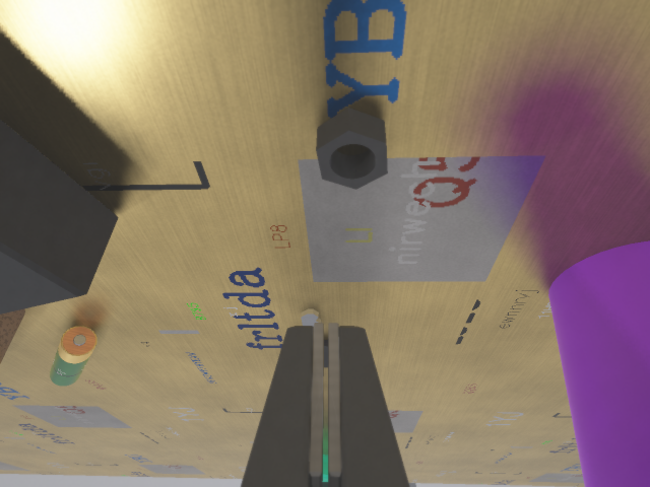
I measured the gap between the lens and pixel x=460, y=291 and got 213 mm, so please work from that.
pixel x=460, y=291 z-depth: 213 mm
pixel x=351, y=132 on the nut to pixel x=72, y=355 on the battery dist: 218 mm
